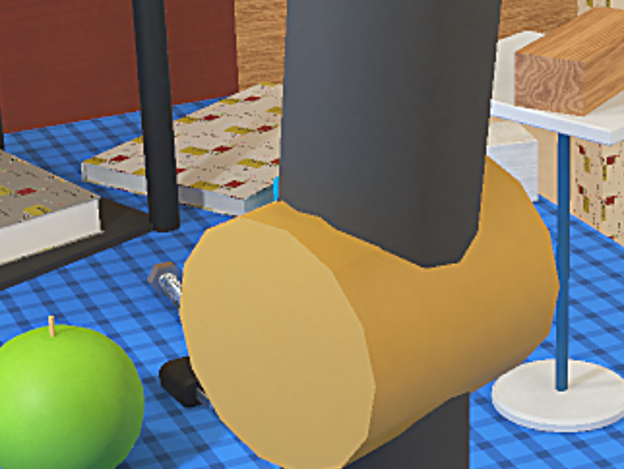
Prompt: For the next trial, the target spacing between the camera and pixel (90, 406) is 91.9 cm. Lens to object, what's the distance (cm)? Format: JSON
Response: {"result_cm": 86.5}

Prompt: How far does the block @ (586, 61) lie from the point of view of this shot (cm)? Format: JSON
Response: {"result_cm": 83}

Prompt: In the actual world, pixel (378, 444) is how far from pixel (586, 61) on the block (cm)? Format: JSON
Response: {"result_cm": 24}

